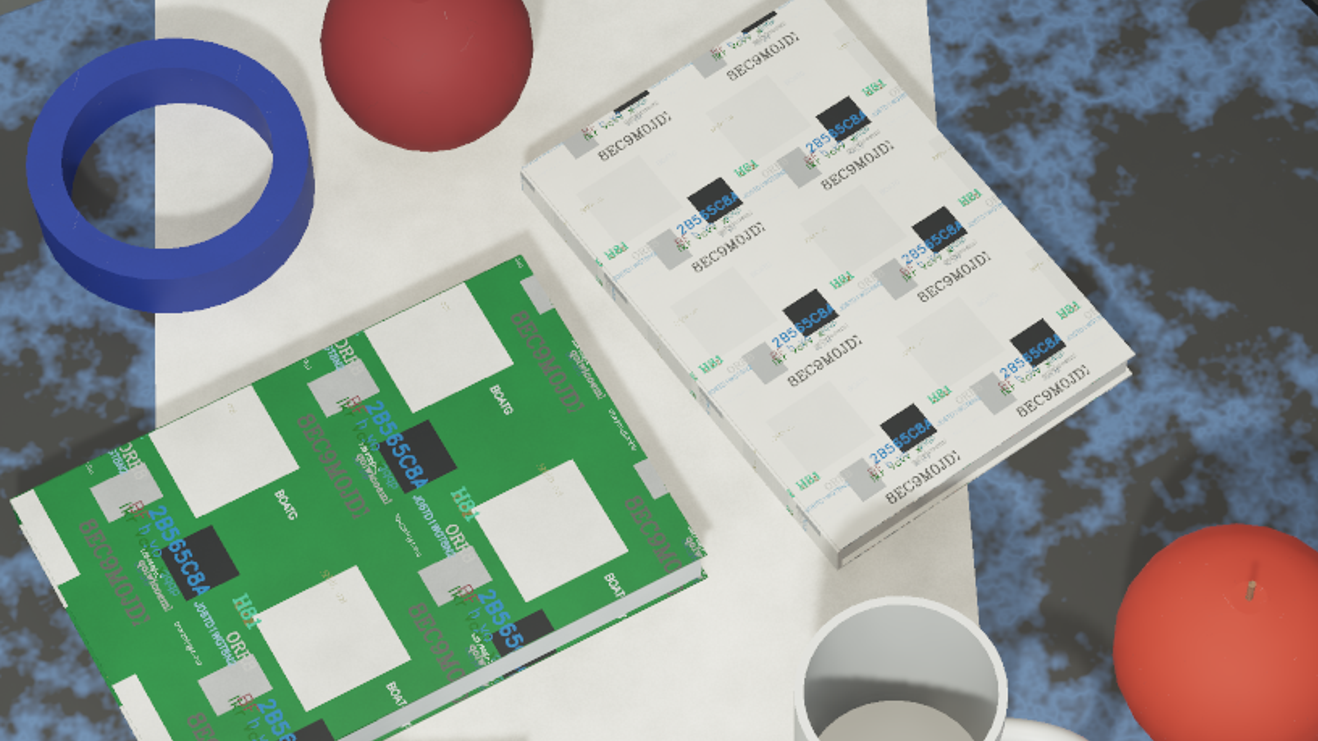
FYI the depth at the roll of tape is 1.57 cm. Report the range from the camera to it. It looks closer to 1.57 m, so I'd double-check that 1.57 cm.
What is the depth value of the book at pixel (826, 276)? Looks like 1.54 m.
